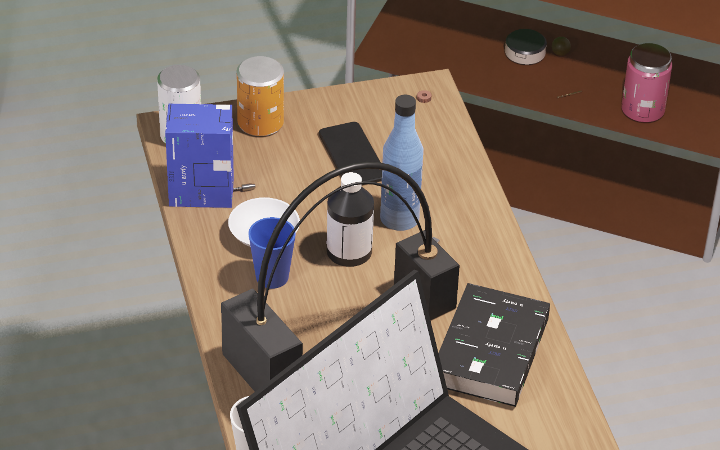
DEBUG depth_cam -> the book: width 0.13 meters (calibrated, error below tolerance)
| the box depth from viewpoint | 3.21 meters |
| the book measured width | 0.13 meters |
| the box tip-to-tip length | 0.16 meters |
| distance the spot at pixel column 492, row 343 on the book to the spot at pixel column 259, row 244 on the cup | 0.38 meters |
